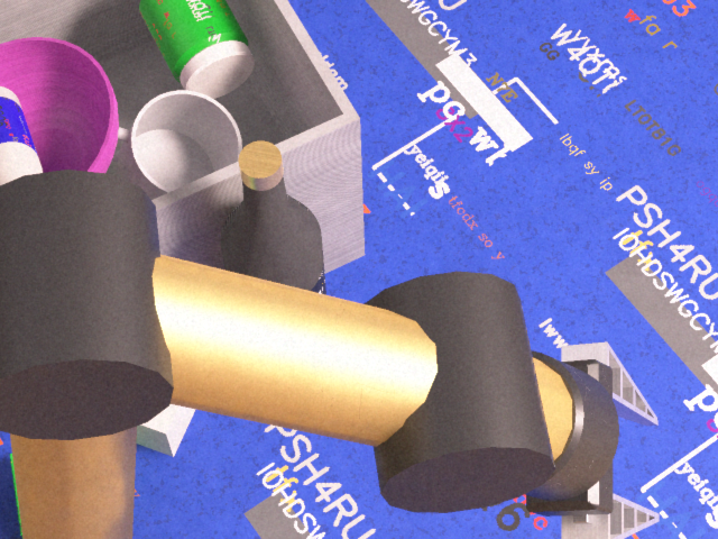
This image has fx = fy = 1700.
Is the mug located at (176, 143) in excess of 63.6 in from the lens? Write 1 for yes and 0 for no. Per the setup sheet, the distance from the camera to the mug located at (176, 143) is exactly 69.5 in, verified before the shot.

1

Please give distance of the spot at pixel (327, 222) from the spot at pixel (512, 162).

about 10 in

